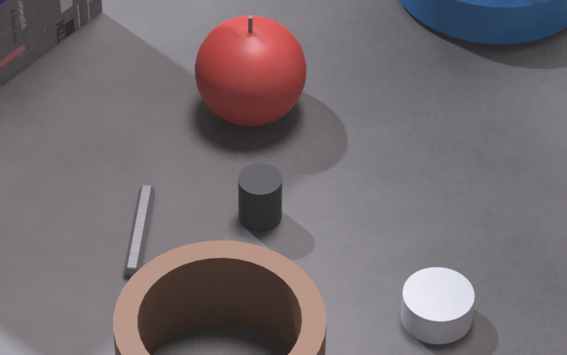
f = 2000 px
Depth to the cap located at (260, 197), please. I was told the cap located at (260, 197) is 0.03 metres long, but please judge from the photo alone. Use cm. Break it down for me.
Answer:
Actual size ≈ 3.5 cm
Edges: (260, 163), (260, 231)
Apparent size = 231 − 163 = 68 px
Distance from the camera = focal length × actual size / apparent size = 2000 × 3.5 / 68 = 102.9 cm
